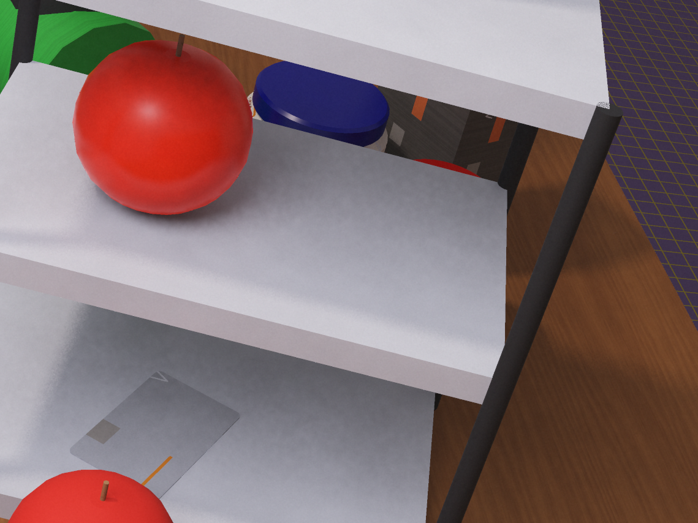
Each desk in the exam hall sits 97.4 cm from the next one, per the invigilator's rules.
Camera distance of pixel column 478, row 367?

Approximately 69.2 cm

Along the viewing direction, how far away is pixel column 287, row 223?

Approximately 74.9 cm

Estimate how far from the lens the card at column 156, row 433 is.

Approximately 81.5 cm

